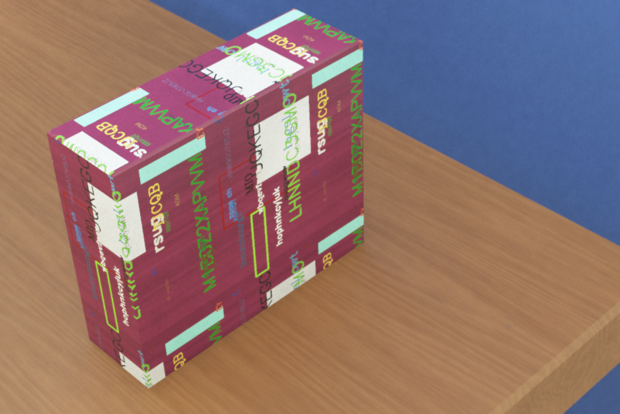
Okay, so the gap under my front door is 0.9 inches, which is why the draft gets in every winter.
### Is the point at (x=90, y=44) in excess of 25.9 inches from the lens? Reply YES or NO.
NO

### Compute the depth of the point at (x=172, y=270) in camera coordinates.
12.6 inches

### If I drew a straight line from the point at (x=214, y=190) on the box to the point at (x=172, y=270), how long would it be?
1 inch

